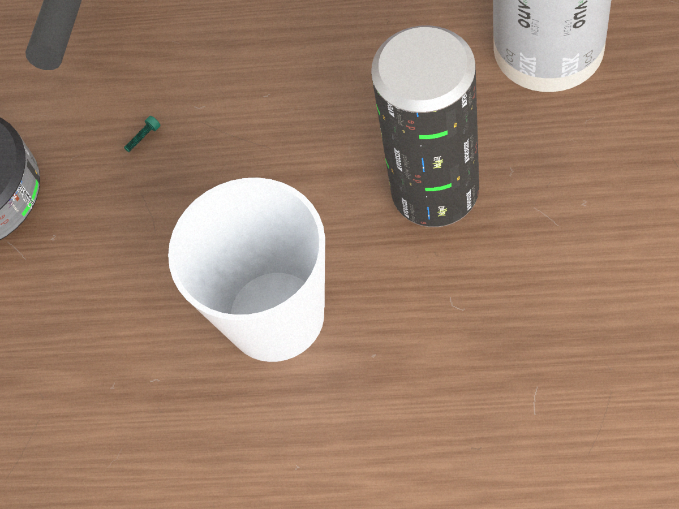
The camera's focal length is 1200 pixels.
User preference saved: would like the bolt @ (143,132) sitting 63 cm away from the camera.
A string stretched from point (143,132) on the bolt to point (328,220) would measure 14 cm.
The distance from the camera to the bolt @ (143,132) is 76 cm.
